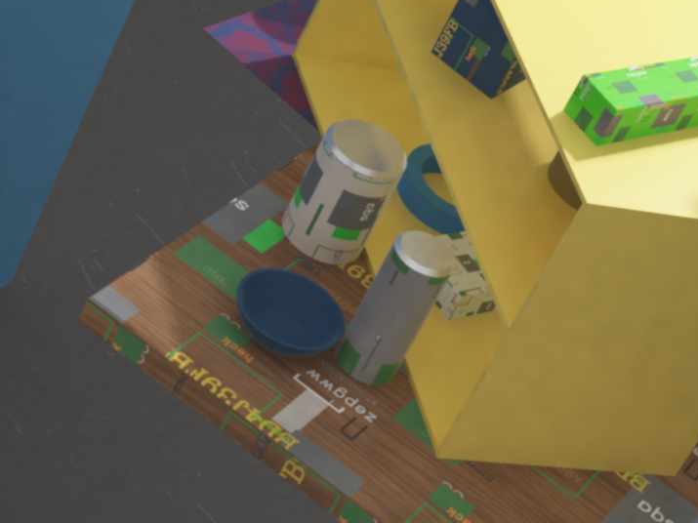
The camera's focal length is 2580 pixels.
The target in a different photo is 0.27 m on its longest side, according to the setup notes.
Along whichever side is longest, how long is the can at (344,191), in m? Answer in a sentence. It measures roughly 0.13 m.
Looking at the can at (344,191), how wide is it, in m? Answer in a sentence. I'd put it at 0.07 m.
